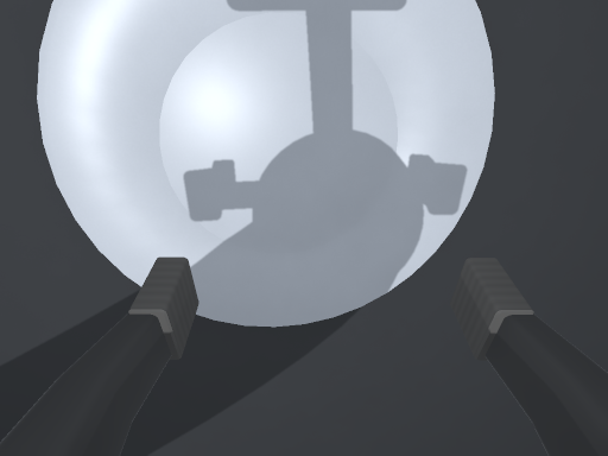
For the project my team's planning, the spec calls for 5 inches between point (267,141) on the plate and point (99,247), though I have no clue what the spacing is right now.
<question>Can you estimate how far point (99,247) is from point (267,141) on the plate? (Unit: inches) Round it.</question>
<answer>Roughly 4 inches.</answer>
